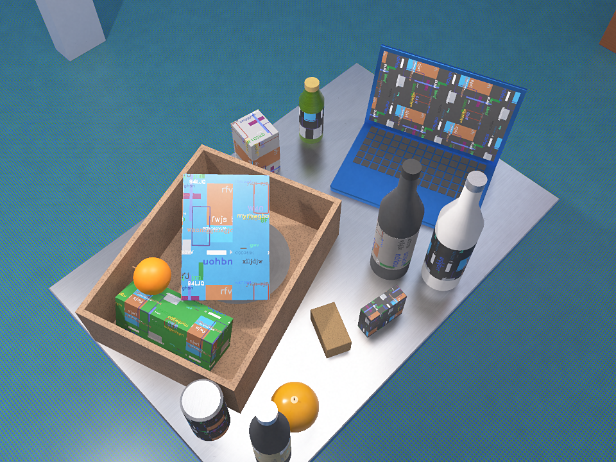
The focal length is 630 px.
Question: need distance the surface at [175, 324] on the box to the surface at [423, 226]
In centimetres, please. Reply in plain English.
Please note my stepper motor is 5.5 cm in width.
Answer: It comes to 53.2cm.

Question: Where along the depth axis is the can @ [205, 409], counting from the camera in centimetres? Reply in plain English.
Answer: Depth: 95cm.

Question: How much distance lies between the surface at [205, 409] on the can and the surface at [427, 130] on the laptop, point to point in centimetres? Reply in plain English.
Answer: About 75.6cm, straight-line.

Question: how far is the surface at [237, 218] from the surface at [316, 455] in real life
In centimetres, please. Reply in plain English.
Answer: Around 42.2cm.

